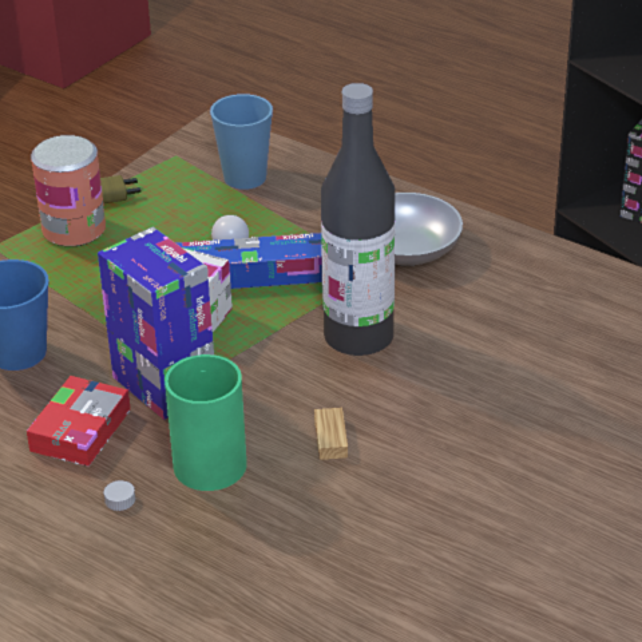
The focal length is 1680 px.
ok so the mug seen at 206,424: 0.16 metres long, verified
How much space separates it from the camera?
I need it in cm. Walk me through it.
Real span = 16.0 cm (as stated)
Edge pixels: (201, 354), (210, 489)
Apparent span = √((210 − 201)² + (489 − 354)²) = 135 px
Distance from the camera = focal length × real span ÷ apparent span = 1680 × 16.0 ÷ 135 = 199.1 cm
